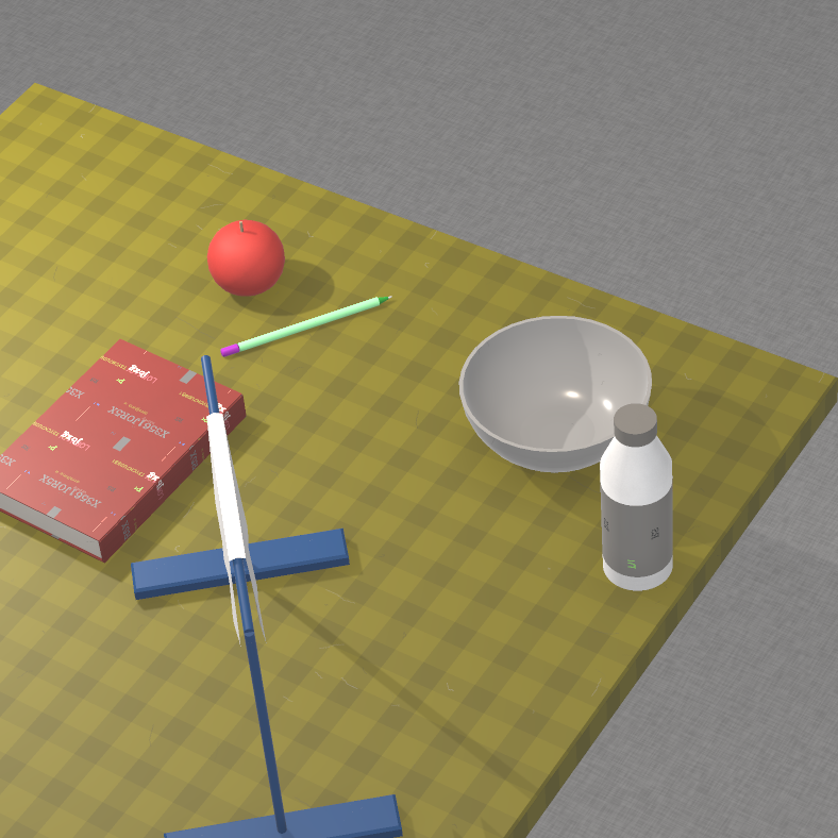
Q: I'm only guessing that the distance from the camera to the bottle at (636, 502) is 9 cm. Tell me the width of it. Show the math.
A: Distance: about 201.8 cm
Edge pixels: (601, 497), (671, 495)
Apparent span = sqrt((671 - 601)^2 + (497 - 495)^2) = 70 px
Focal length: about 2860 px
Physical span = distance * apparent span / focal length = 201.8 * 70 / 2860 = 4.9 cm
